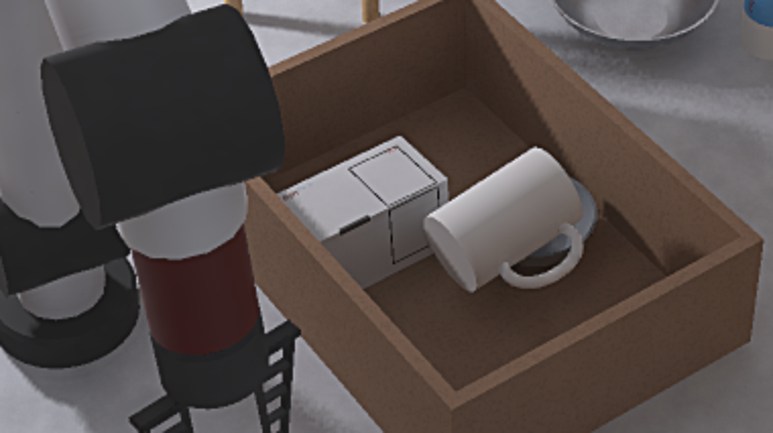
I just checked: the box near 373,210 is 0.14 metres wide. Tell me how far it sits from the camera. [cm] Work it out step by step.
True size = 14.0 cm (as stated)
Opposite edges: (319, 241), (447, 178)
Size in the image = √((447 - 319)² + (241 - 178)²) = 143 px
Focal length ≈ 2170 px
Depth = focal length × true size / size in the image = 2170 × 14.0 / 143 = 212.4 cm
